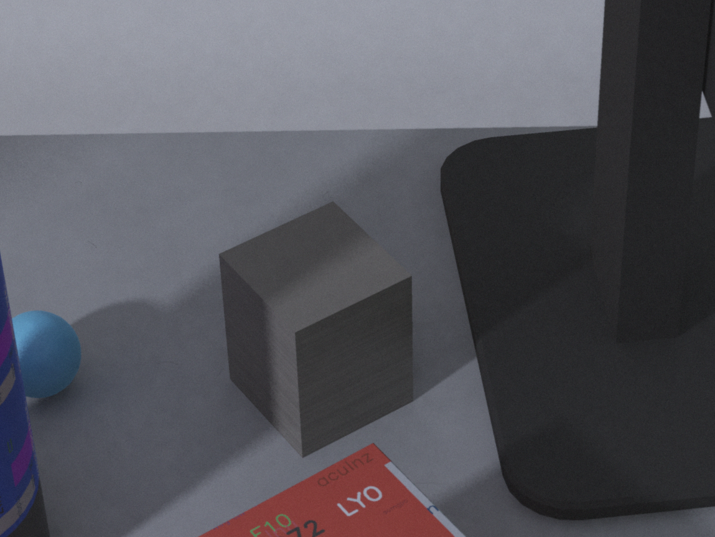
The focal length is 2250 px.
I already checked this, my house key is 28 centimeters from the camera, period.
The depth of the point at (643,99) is 81 centimeters.
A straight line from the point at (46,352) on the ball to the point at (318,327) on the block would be 11.5 centimeters long.
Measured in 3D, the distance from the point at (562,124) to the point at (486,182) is 155.2 centimeters.
